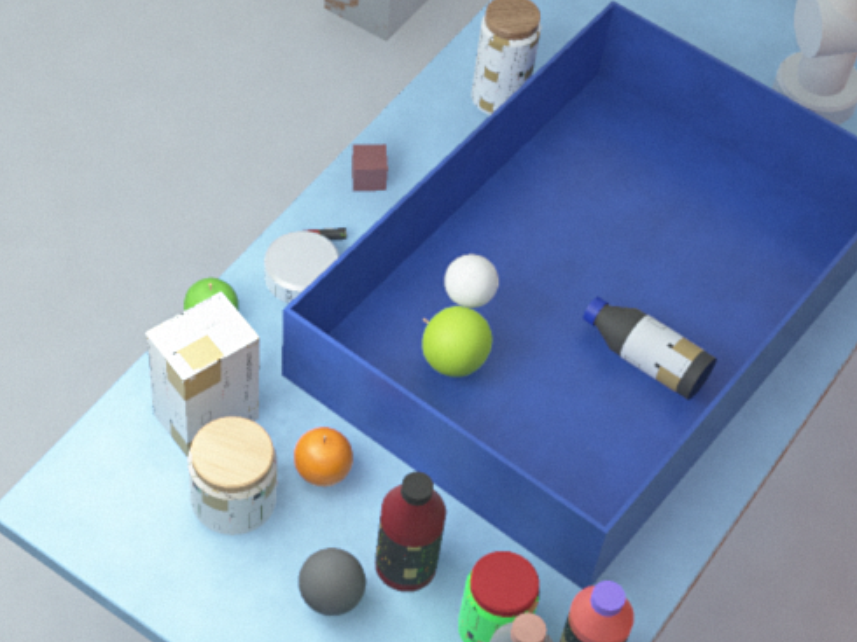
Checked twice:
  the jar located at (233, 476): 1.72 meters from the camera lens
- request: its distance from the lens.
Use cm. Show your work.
Distance from the camera = 172.0 cm, as given
So the depth is 172.0 cm.
